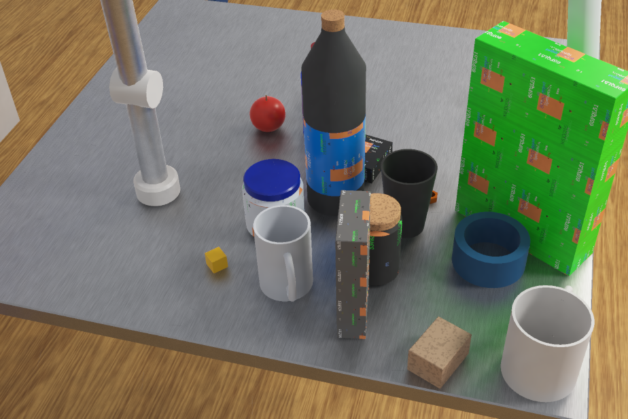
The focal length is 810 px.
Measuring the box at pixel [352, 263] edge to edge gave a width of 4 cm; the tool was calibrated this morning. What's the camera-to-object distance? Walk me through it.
Actual size = 4.0 cm (given)
Endpoints: (335, 264), (368, 265)
Apparent size = √((368 − 335)² + (265 − 264)²) = 33 px
Distance = focal length × actual size / apparent size = 810 × 4.0 / 33 = 98.2 cm
